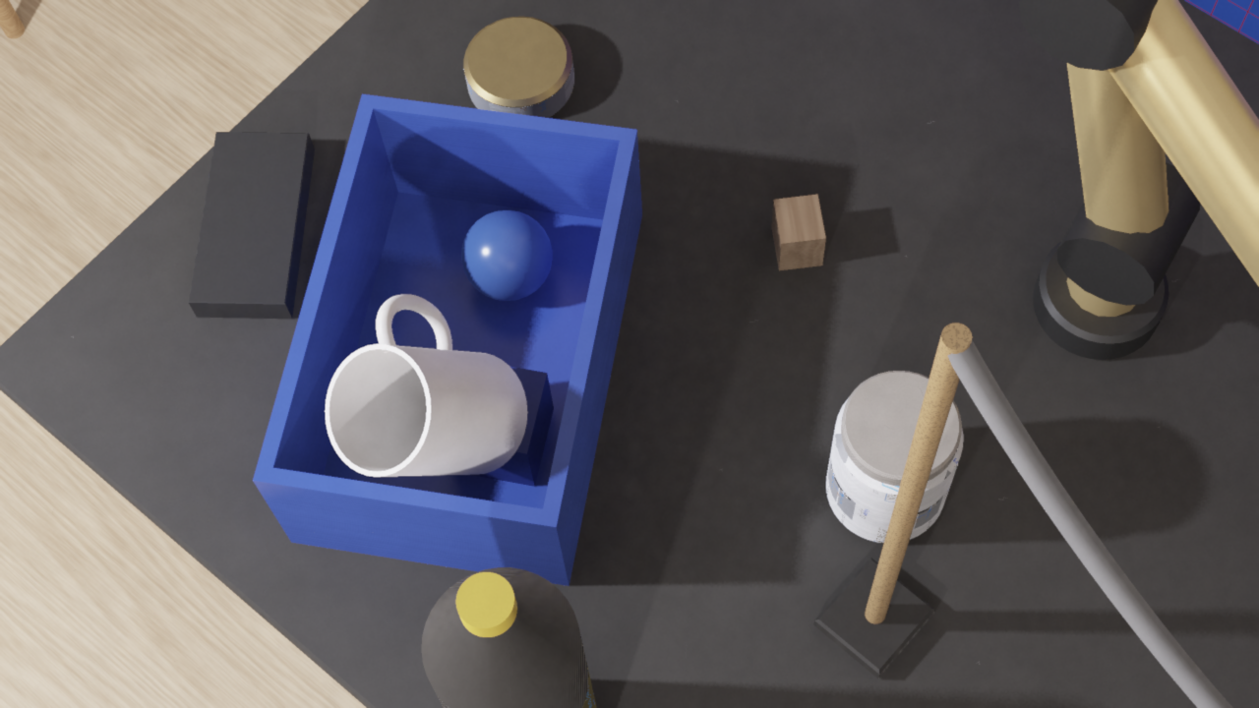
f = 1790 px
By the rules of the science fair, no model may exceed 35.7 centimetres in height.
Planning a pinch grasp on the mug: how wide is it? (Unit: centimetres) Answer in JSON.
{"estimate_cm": 12.8}

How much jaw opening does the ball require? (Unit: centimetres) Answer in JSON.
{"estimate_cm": 6.5}

